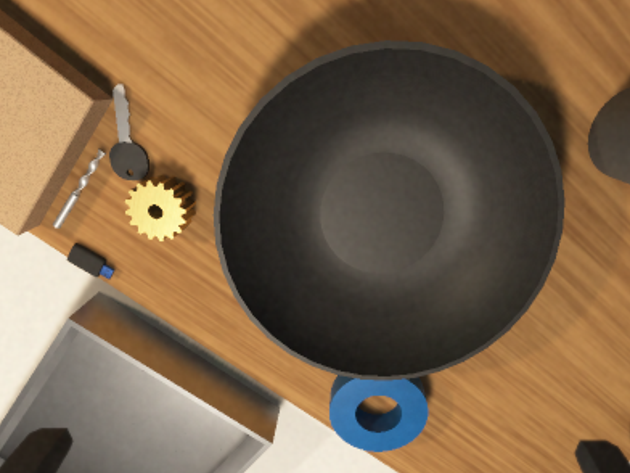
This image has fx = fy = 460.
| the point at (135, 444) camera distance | 344 millimetres |
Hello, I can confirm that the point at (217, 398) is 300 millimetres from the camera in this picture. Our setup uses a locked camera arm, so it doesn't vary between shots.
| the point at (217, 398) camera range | 300 millimetres |
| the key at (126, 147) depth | 277 millimetres |
